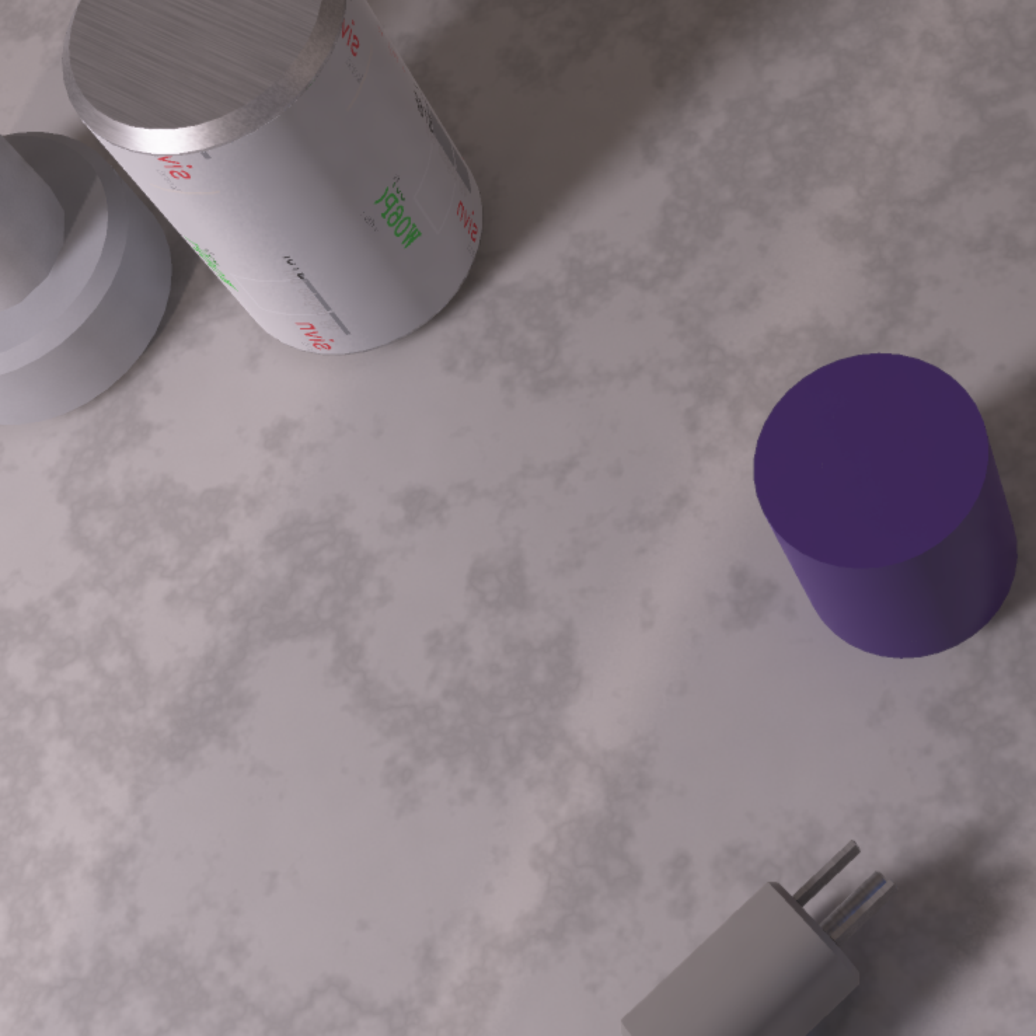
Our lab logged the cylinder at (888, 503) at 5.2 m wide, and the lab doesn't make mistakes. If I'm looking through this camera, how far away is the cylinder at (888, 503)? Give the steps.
5.2 m can't be right, so I'll go by the picture.
Actual span ≈ 5.2 cm
Edge pixels: (777, 538), (998, 475)
Apparent span = √((998 − 777)² + (538 − 475)²) = 230 px
Focal length ≈ 2220 px
Depth = focal length × actual span / apparent span = 2220 × 5.2 / 230 = 50.2 cm
